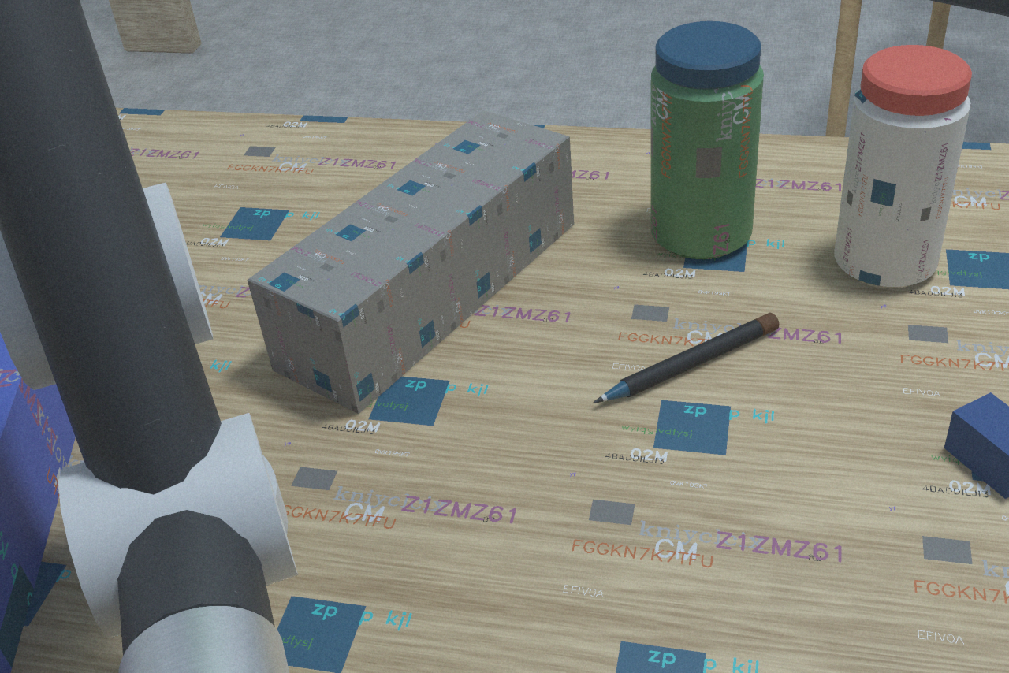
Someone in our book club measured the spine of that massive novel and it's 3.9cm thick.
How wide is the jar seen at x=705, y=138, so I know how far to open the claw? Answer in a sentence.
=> My estimate is 6.2cm.
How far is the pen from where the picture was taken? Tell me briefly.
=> Looks like 63.7cm.
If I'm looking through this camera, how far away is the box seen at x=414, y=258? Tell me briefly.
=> Estimated at 63cm.
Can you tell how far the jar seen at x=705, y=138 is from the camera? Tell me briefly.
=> 65.8cm.
